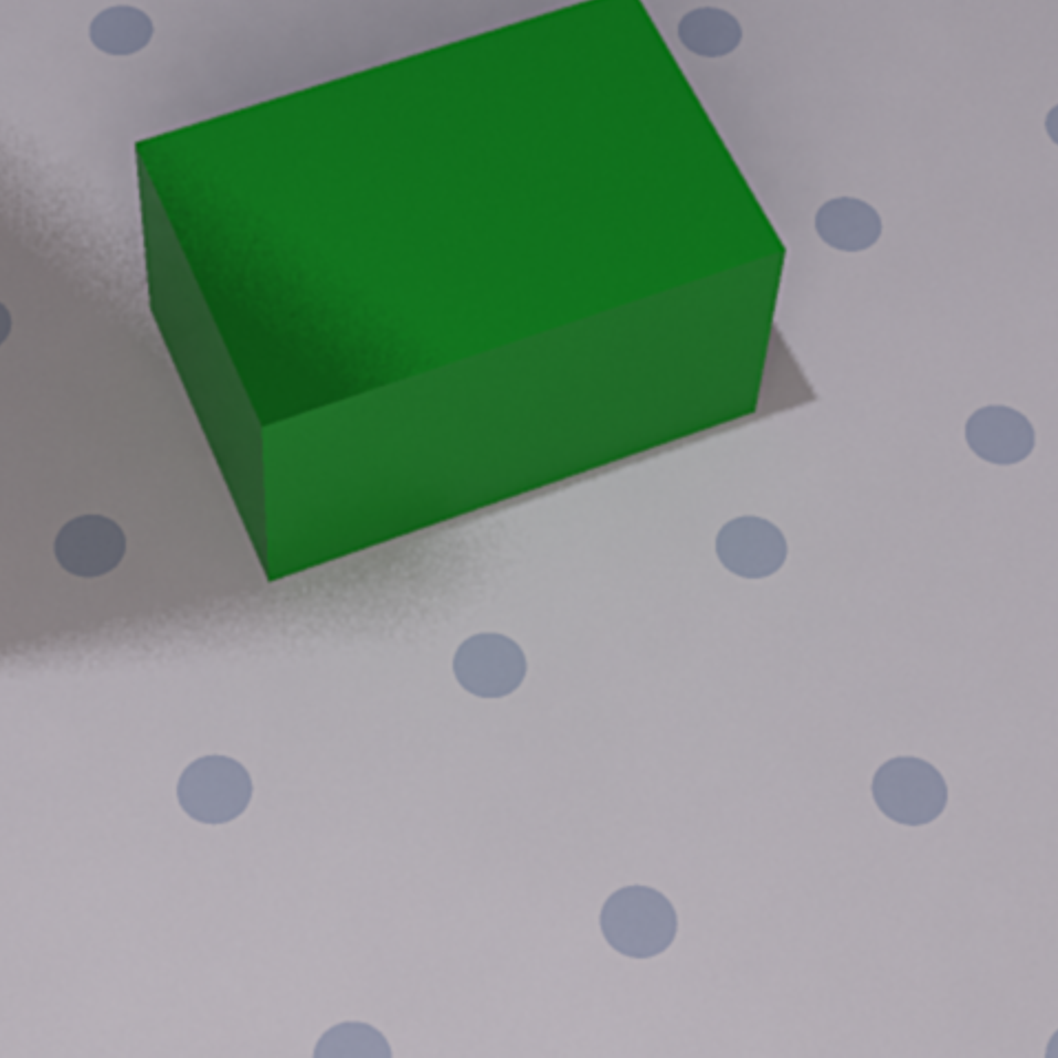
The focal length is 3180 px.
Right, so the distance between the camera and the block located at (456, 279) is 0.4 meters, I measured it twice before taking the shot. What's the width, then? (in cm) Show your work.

Distance = 40.0 cm (given)
Edges: (177, 371), (740, 174)
Apparent size = sqrt((740 - 177)^2 + (371 - 174)^2) = 596 px
True size = distance * apparent size / focal length = 40.0 * 596 / 3180 = 7.5 cm
